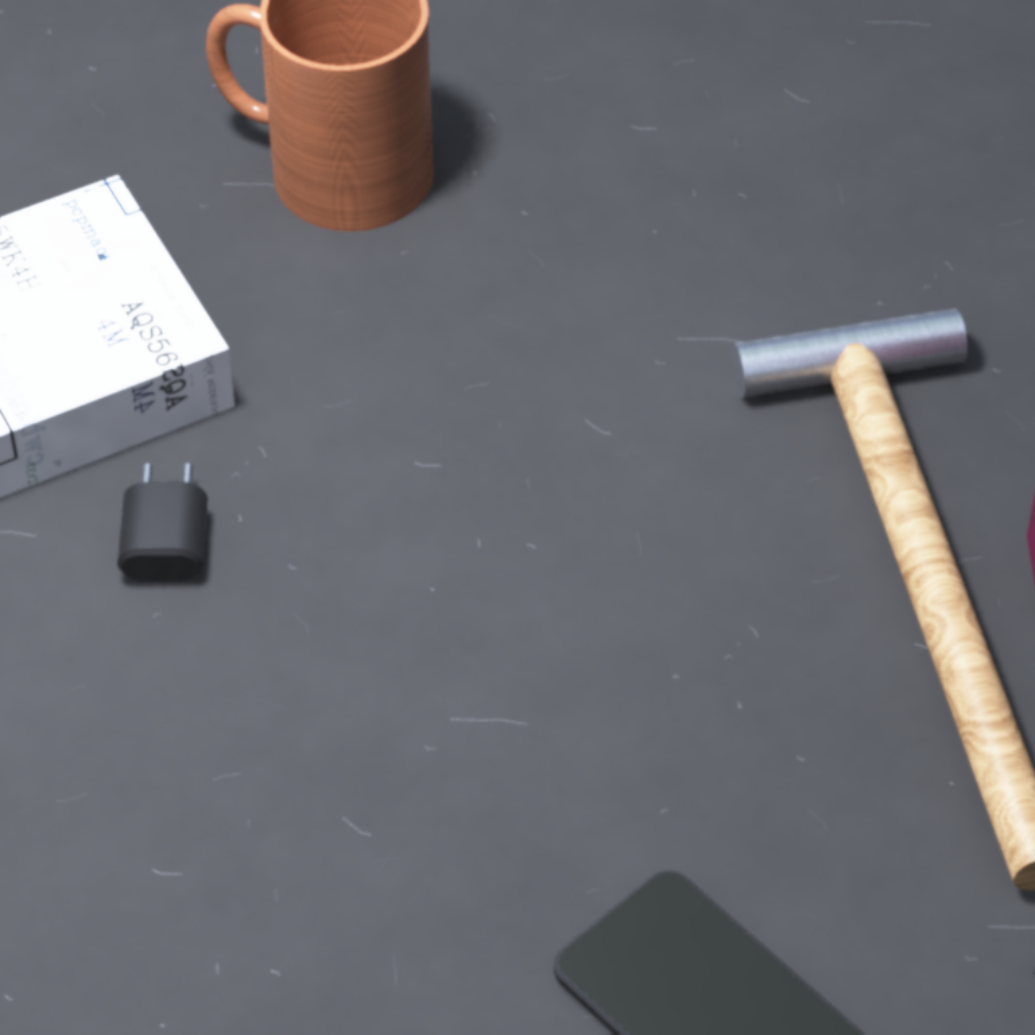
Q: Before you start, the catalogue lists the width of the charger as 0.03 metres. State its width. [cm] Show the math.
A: Actual span = 3.0 cm (as stated)
So the width is 3.0 cm.
